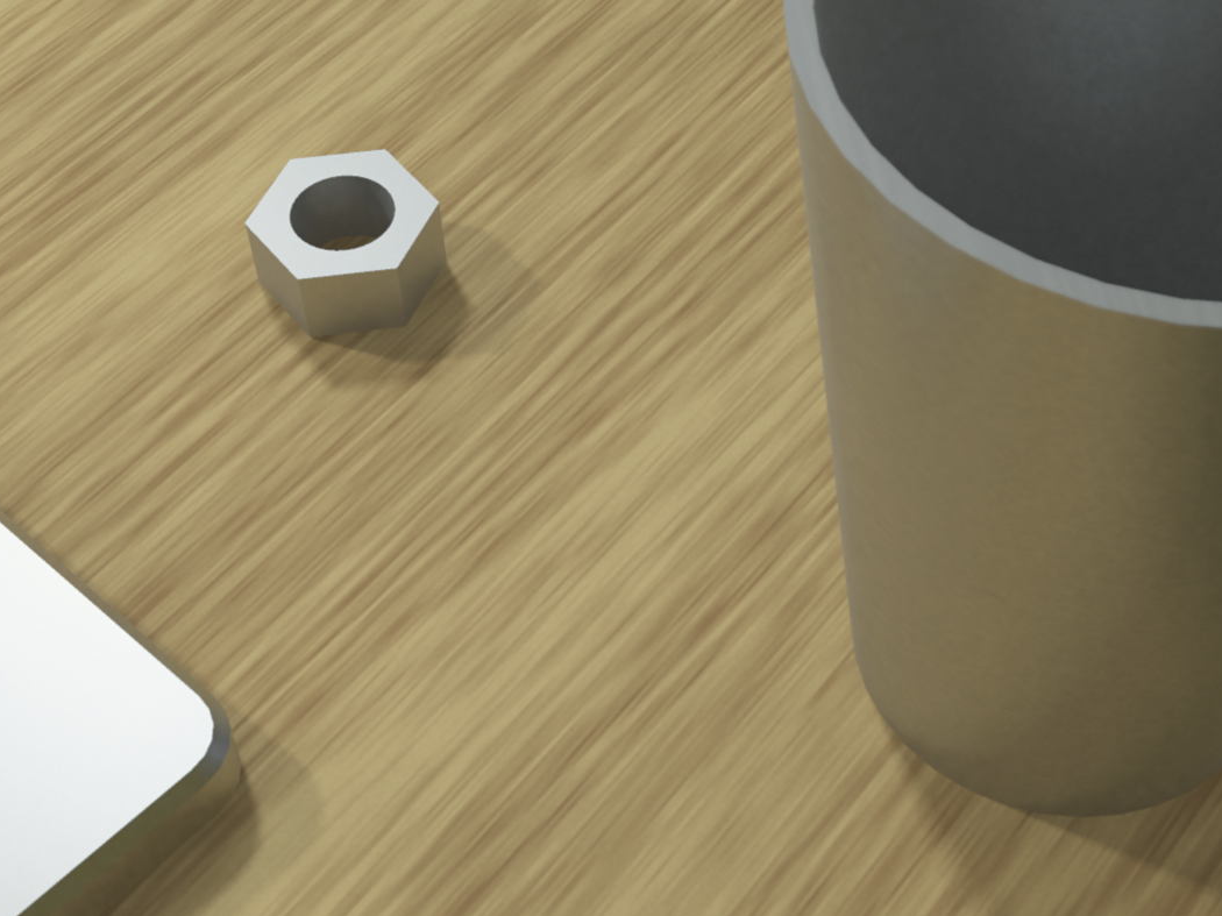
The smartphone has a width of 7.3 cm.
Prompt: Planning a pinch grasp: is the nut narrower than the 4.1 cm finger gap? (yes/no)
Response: yes

